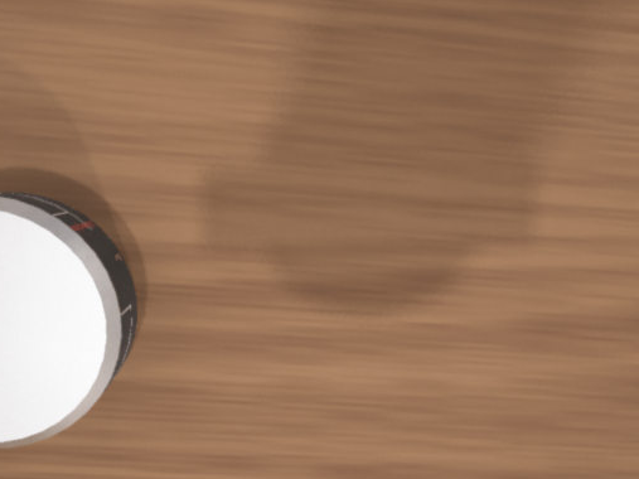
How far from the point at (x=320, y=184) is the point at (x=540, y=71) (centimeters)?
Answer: The distance is about 9 centimetres.
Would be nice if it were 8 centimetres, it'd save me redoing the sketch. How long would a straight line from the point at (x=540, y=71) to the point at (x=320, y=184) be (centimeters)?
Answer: roughly 9 centimetres
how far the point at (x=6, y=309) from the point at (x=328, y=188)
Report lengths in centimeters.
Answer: approx 12 centimetres
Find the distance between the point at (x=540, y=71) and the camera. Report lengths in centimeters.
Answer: Somewhere near 24 centimetres.
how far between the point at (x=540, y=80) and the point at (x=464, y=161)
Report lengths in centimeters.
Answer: It comes to 4 centimetres.
